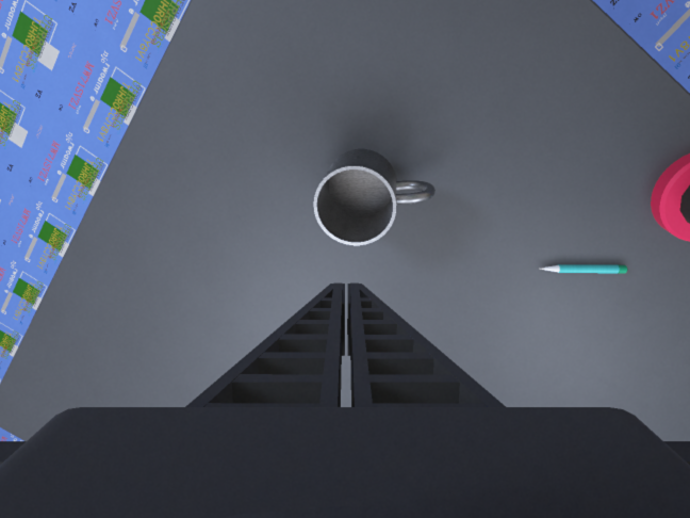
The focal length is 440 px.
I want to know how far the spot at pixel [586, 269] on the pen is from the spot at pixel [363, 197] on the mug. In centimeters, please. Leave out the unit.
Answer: 25.1
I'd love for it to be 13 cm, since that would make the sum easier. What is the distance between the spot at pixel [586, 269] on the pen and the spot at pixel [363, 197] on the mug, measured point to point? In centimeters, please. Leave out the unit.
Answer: 25.1
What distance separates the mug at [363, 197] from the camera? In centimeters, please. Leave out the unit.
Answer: 47.3
